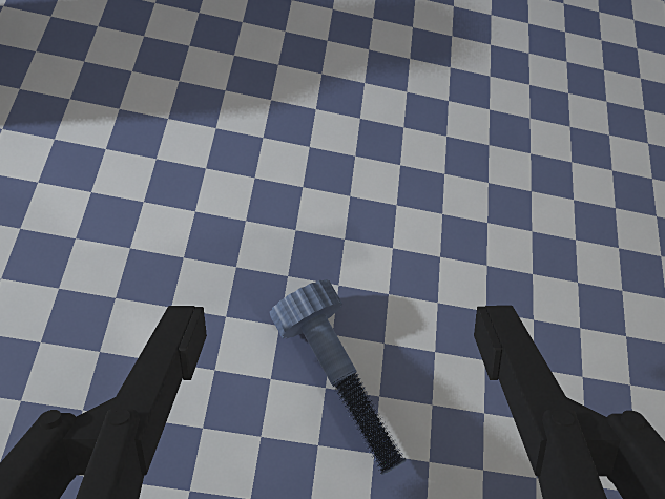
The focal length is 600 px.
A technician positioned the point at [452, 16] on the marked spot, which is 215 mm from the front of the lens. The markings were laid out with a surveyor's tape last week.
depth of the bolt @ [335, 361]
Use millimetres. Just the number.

145

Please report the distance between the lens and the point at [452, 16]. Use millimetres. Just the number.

215

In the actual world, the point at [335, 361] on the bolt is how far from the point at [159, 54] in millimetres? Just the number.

112

